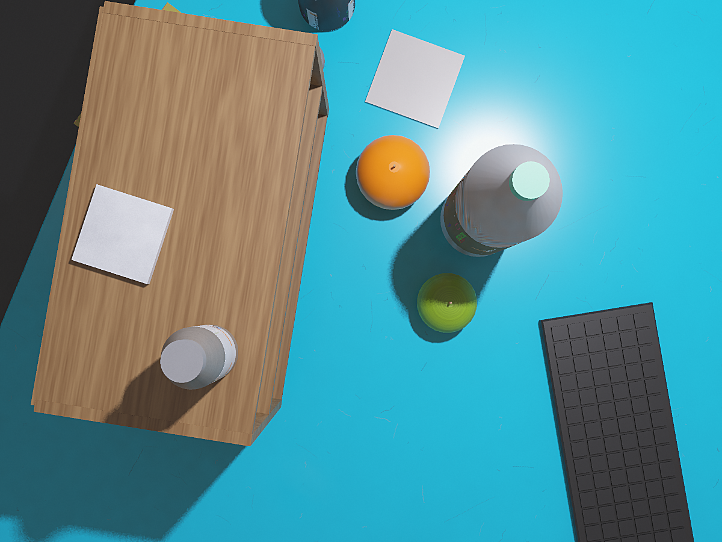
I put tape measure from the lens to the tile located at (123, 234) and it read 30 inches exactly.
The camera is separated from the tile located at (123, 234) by 30 inches.
